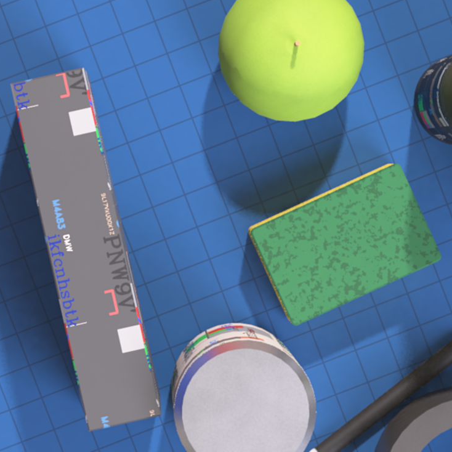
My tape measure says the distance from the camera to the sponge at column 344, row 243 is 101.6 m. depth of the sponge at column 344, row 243 101.6 m can't be right. It looks like about 101.6 cm.
